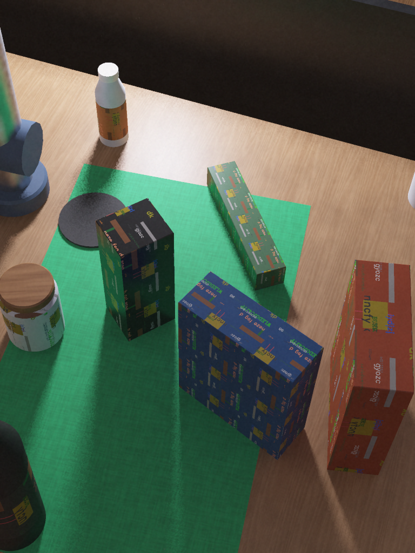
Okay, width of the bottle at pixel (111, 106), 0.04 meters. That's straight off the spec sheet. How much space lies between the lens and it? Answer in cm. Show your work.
Physical size = 4.0 cm (from the question)
Endpoints: (96, 106), (126, 103)
Size in the image = sqrt((126 - 96)^2 + (106 - 103)^2) = 30 px
Focal length ≈ 890 px
Distance = focal length * physical size / size in the image = 890 * 4.0 / 30 = 118.7 cm
